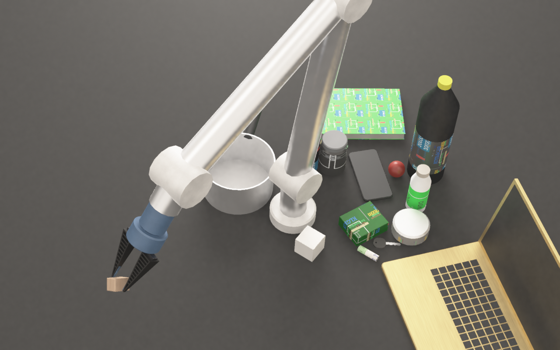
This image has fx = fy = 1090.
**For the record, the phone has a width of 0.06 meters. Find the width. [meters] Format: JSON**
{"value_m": 0.06}

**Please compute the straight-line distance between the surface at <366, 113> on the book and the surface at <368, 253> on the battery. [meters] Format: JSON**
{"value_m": 0.34}

